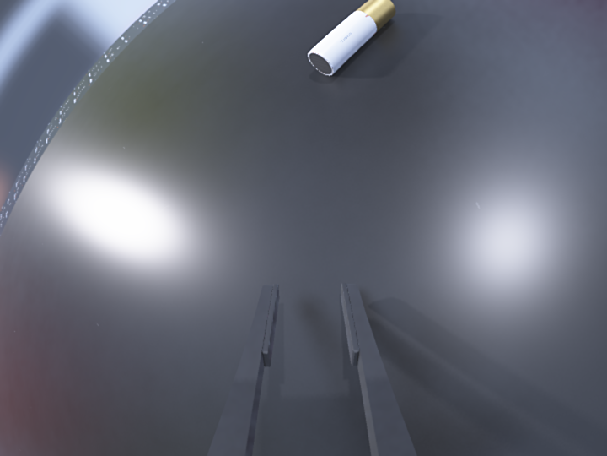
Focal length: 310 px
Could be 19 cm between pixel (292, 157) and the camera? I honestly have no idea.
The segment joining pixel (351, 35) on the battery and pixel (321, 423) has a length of 18.8 cm.
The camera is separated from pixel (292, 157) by 14.9 cm.
